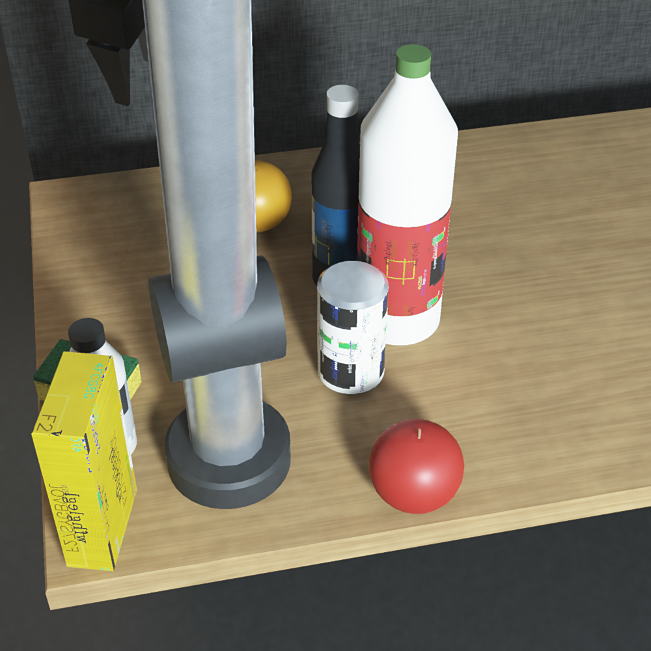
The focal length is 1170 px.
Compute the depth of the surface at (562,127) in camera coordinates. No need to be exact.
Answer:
I'd estimate 147 centimeters.
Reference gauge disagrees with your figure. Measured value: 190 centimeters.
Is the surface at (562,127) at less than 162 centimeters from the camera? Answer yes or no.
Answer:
no
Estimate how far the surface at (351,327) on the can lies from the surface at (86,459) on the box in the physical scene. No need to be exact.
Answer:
I get 38 centimeters.
